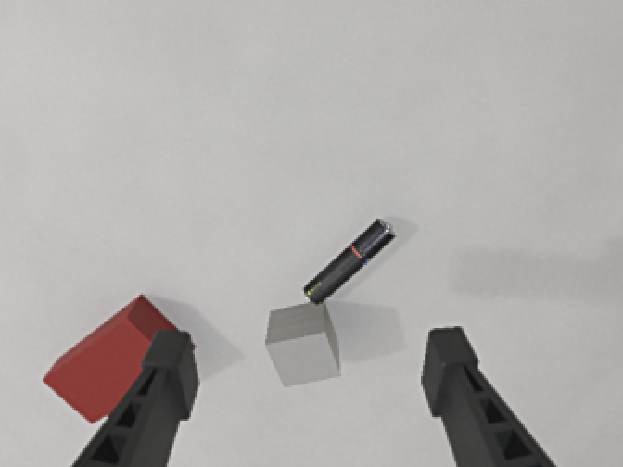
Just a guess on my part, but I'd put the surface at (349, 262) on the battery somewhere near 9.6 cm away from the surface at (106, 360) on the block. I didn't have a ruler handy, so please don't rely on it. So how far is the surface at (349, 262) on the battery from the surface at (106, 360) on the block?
12.2 cm

